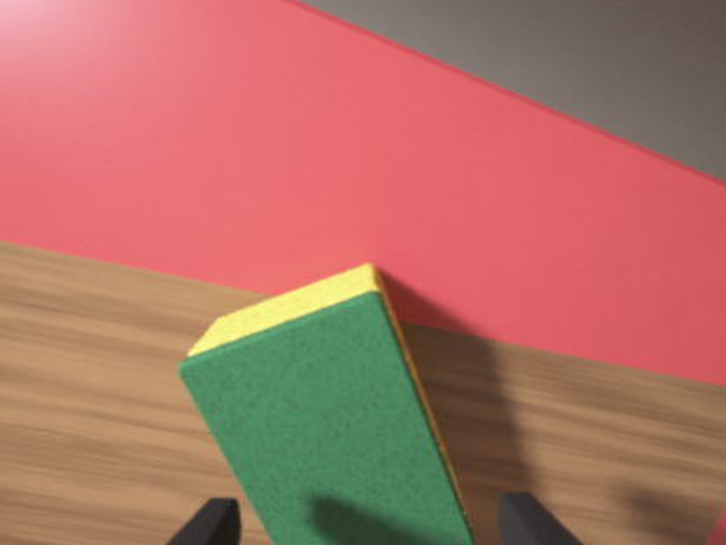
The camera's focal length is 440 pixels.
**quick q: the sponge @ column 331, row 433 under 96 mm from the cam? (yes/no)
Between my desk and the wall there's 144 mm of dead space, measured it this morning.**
No

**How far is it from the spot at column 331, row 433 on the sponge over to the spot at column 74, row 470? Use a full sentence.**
A straight line from the spot at column 331, row 433 on the sponge to the spot at column 74, row 470 would be 110 mm long.

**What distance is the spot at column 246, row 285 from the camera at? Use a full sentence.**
The distance from the camera to the spot at column 246, row 285 is 142 mm.

